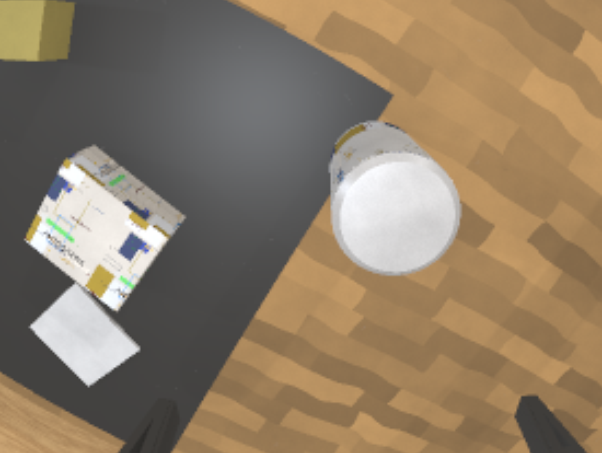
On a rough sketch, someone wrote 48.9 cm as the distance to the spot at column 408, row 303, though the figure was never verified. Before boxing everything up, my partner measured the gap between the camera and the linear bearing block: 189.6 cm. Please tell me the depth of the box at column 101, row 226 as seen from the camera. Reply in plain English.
Around 32 cm.
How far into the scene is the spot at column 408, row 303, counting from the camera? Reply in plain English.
The depth is 38.3 cm.
